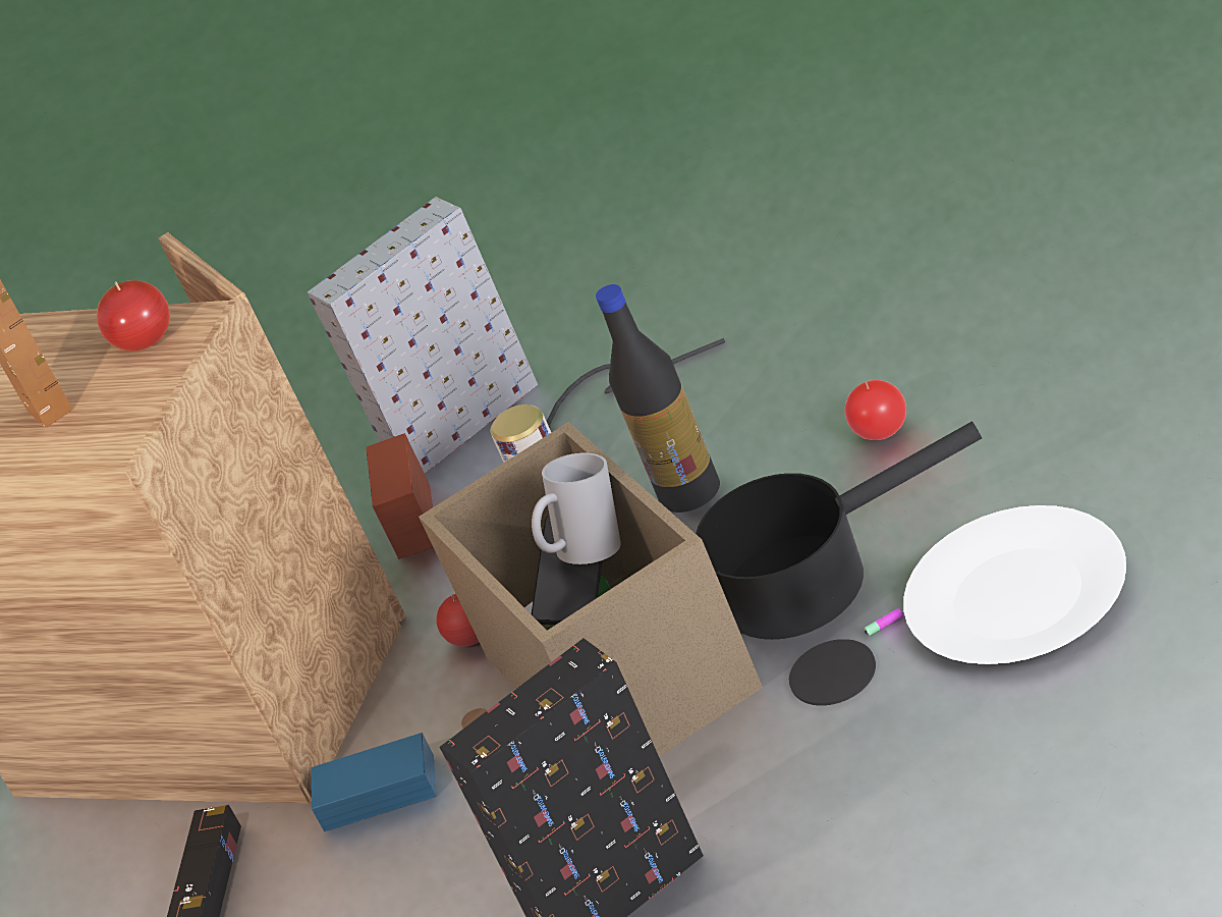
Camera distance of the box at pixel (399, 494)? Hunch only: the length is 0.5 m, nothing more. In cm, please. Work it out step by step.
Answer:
Real size ≈ 14.7 cm
Edges: (381, 441), (420, 550)
Apparent size = √((420 - 381)² + (550 - 441)²) = 116 px
Focal length ≈ 3040 px
Depth = focal length · real size / apparent size = 3040 · 14.7 / 116 = 385.2 cm
